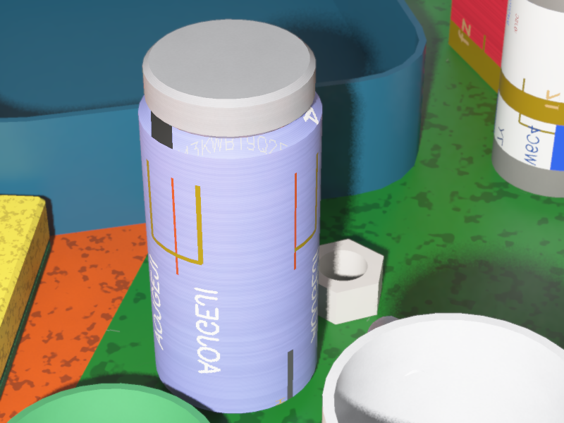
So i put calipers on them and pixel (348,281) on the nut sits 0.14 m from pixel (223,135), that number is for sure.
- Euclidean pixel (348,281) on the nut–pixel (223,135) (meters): 0.14
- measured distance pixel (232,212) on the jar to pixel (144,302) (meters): 0.134
